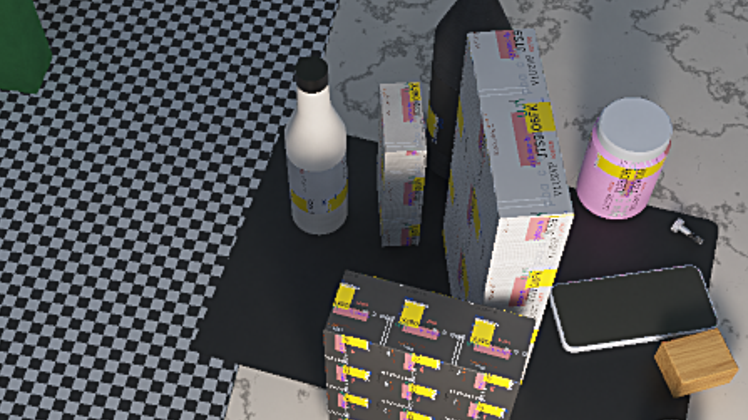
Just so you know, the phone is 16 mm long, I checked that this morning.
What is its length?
That 16 mm doesn't fit this picture. I'd estimate 15.7 cm.

